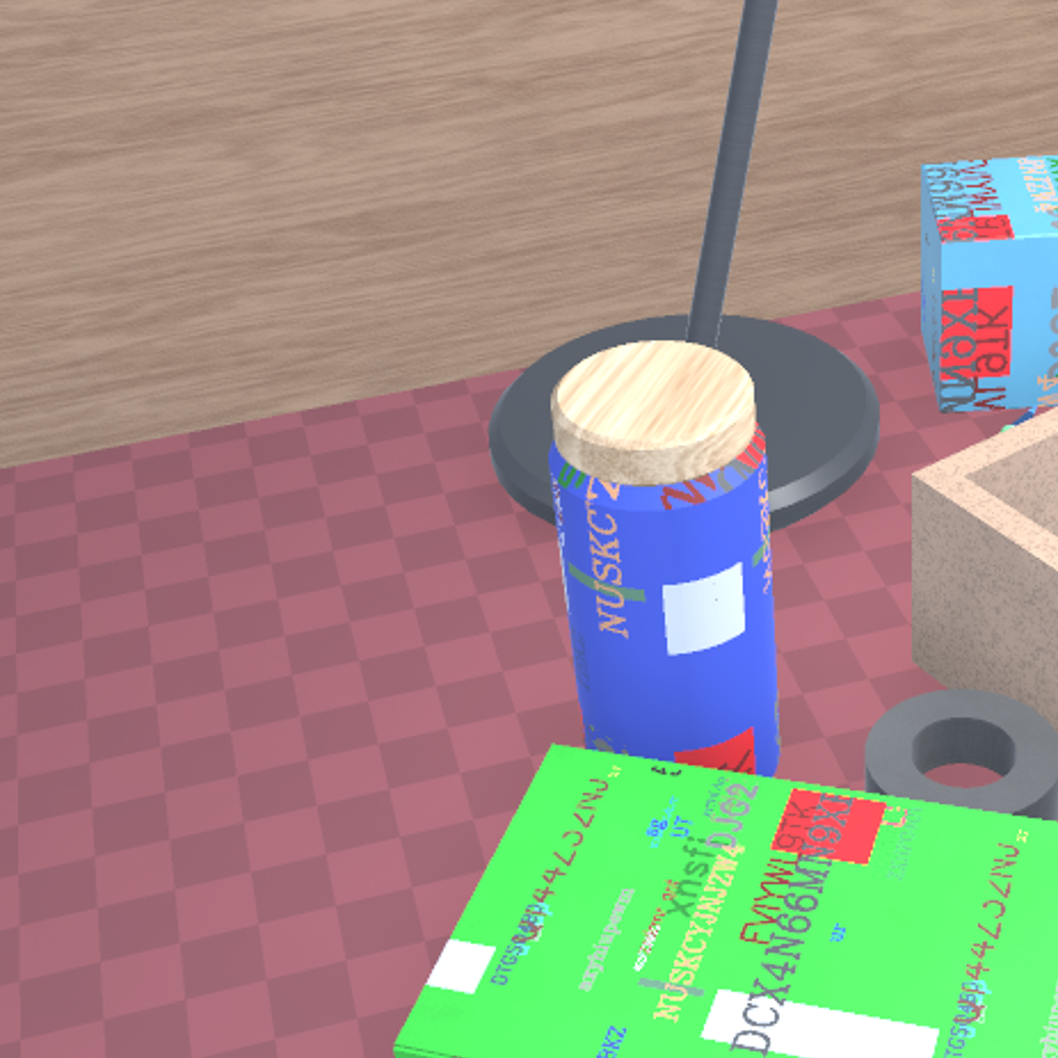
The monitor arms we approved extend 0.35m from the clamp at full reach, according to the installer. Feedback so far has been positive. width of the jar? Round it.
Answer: 0.06m
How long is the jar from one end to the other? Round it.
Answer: 0.12m
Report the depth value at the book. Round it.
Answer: 0.52m
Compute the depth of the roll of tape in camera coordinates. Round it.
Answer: 0.63m
